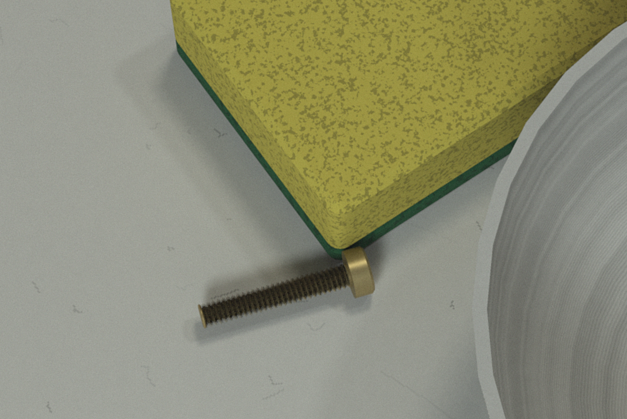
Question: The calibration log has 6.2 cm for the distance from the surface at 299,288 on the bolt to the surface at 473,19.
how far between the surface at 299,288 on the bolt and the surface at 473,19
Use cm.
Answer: 6.2 cm

